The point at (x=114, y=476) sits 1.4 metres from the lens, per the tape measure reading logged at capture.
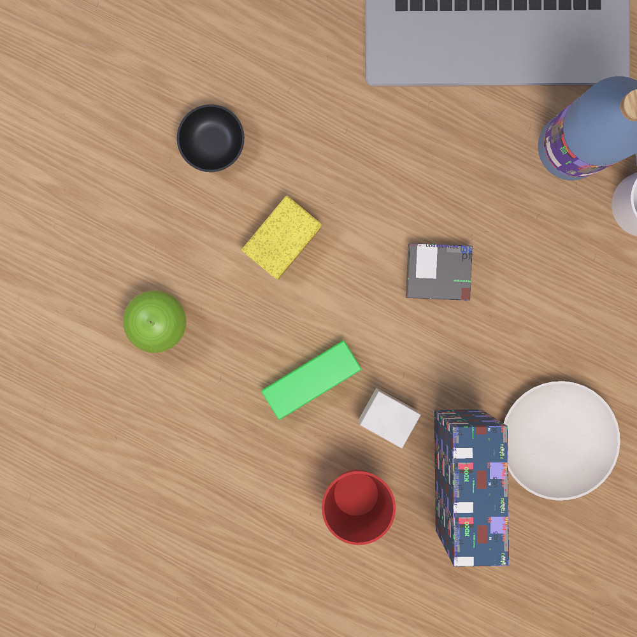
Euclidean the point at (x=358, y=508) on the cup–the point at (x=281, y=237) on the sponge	0.3 metres
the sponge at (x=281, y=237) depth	1.4 metres
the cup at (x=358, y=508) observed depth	1.4 metres
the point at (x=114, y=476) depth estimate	1.4 metres
